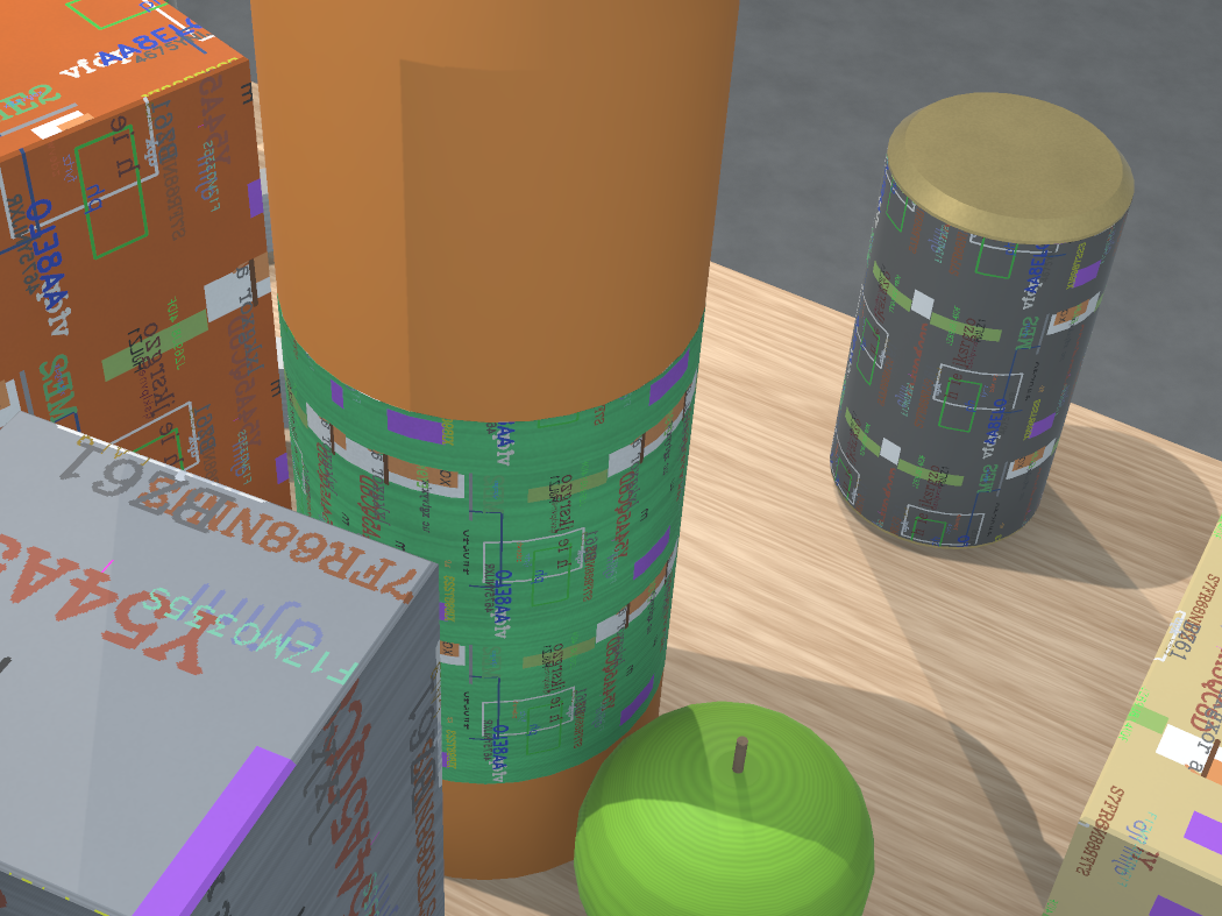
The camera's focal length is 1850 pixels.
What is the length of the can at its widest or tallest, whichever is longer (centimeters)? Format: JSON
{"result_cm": 13.2}

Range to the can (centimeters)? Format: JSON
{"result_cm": 48.6}

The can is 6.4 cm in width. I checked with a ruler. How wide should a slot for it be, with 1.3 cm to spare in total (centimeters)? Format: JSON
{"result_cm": 7.7}

